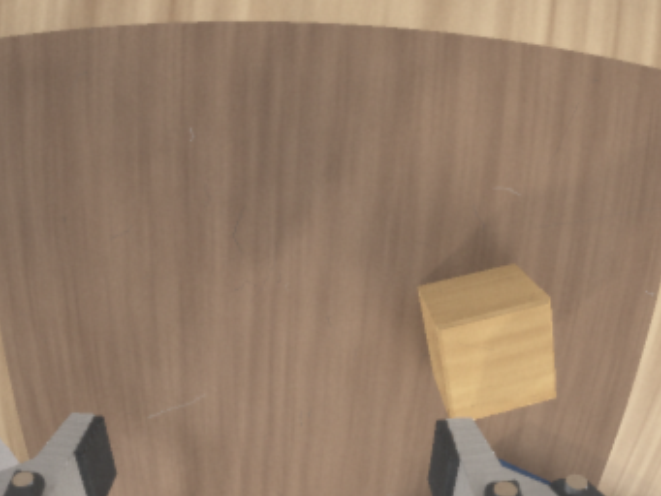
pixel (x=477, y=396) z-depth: 13 centimeters
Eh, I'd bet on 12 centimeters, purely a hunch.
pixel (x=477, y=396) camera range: 13 centimeters
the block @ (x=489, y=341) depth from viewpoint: 13 centimeters
